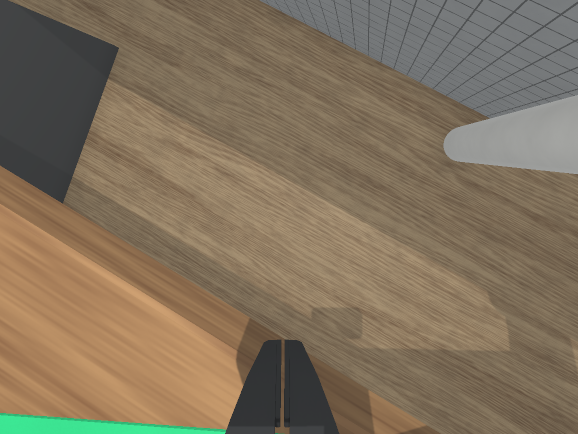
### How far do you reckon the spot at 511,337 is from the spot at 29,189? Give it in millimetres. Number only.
1169

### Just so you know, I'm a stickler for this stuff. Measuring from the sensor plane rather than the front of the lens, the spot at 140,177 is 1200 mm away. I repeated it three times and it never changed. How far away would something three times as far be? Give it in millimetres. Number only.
3600

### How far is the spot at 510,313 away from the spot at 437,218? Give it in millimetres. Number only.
338

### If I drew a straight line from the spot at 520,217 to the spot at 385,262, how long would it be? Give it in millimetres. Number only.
376

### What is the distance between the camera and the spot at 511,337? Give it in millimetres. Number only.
1049

